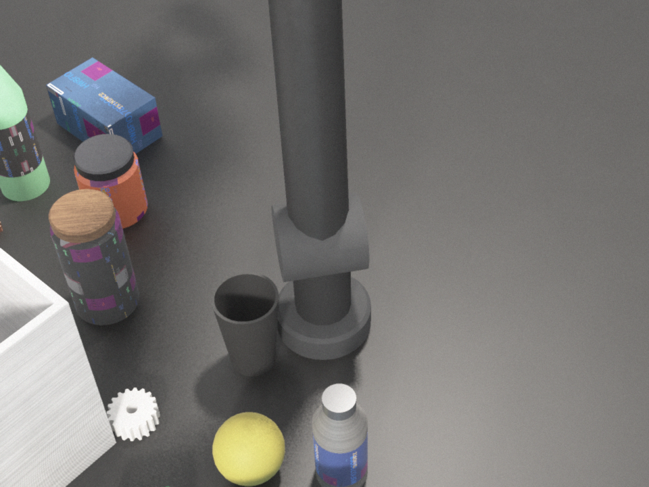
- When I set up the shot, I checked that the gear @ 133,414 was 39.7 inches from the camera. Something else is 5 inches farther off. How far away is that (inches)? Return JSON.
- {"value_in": 44.7}
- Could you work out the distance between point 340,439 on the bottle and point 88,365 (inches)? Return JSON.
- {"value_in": 9.3}
